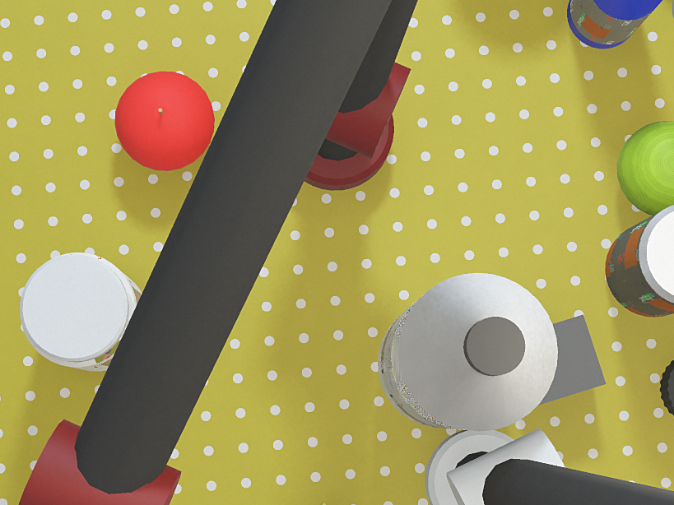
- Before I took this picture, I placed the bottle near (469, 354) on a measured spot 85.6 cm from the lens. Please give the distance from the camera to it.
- 85.6 cm
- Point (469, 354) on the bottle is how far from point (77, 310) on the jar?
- approximately 28.7 cm
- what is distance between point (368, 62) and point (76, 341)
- approximately 25.9 cm
